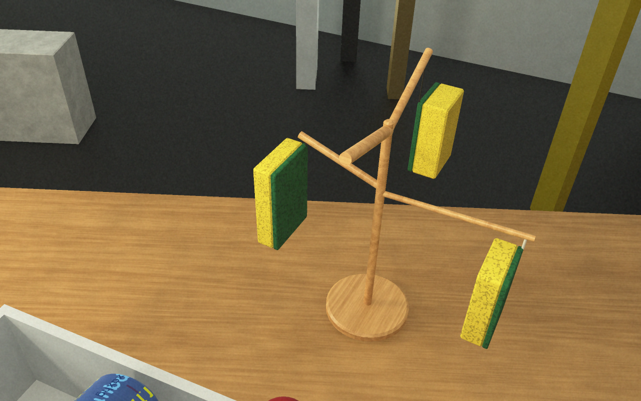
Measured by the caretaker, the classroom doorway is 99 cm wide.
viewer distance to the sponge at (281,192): 63.4 cm.
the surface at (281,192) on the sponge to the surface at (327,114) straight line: 234.4 cm.
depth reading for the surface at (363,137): 277.5 cm.
